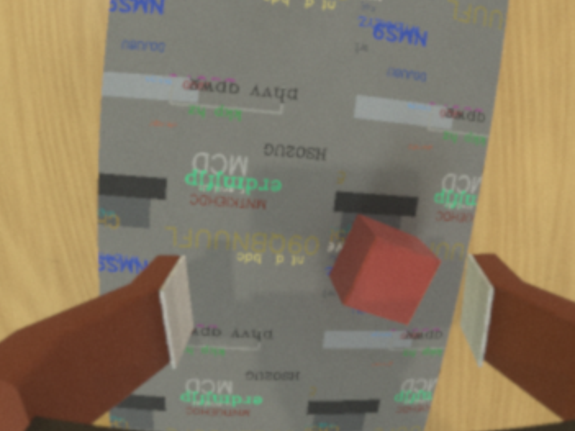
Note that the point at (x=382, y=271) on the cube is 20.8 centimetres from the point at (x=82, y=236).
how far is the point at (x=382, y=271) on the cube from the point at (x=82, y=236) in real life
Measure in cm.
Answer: 20.8 centimetres.
